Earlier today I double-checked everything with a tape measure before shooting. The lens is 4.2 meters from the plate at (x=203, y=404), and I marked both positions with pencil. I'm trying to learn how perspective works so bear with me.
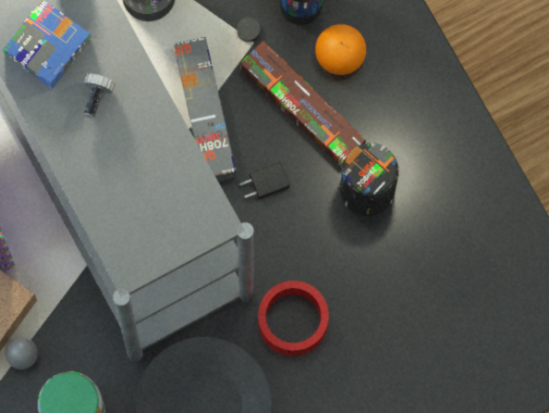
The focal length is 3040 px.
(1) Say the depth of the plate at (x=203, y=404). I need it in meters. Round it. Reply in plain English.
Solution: Depth: 4.2 meters.
